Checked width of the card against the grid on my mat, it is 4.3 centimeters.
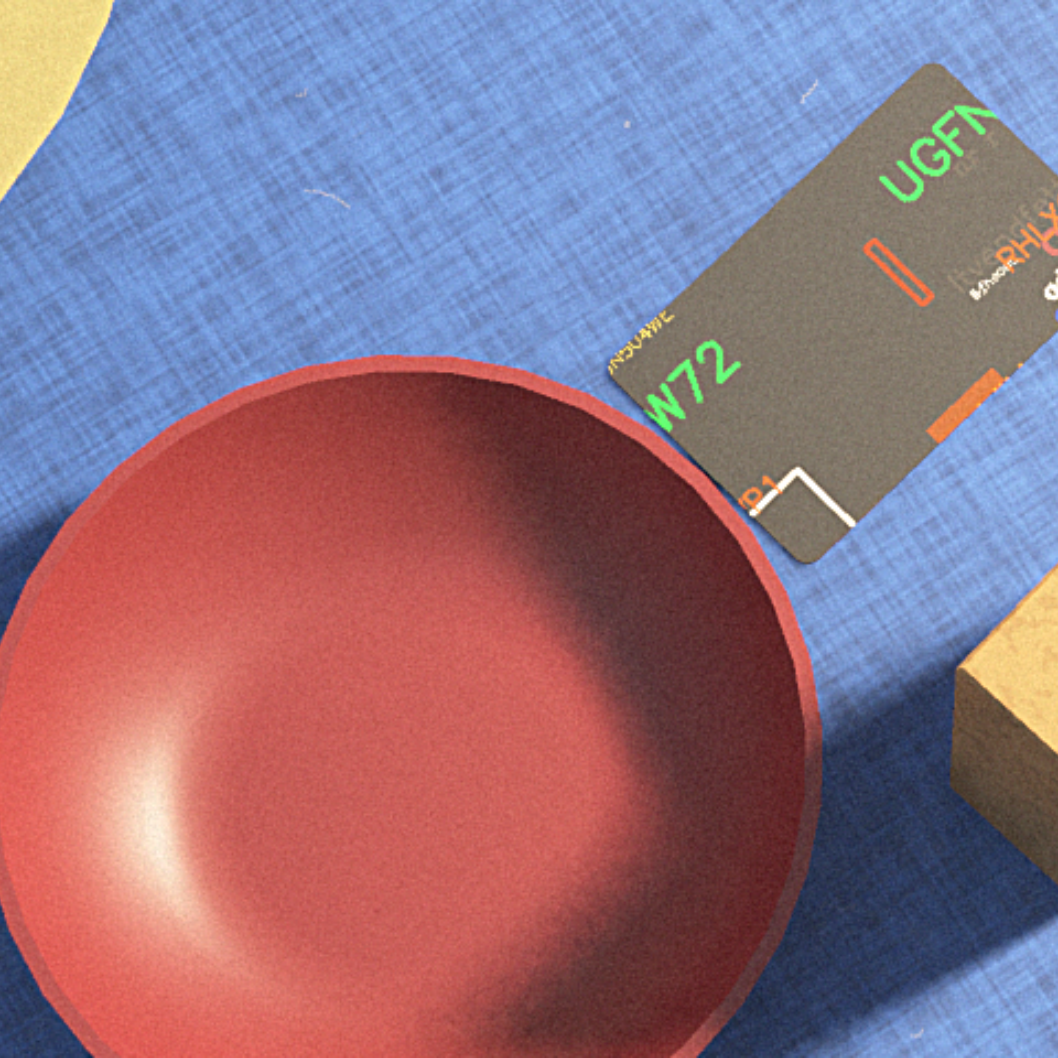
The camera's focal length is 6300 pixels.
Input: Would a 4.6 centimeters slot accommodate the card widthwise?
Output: Yes
